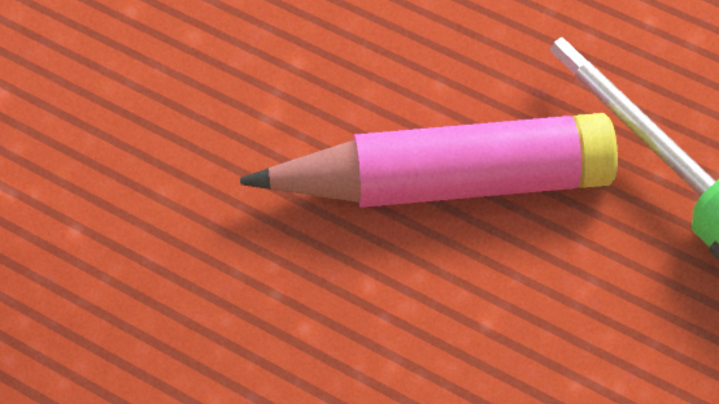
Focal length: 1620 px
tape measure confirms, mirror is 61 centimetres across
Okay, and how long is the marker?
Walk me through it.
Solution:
Distance from the camera ≈ 39.3 cm
Endpoints: (240, 181), (616, 148)
Apparent size = √((616 - 240)² + (181 - 148)²) = 377 px
Physical size = distance from the camera × apparent size / focal length = 39.3 × 377 / 1620 = 9.1 cm
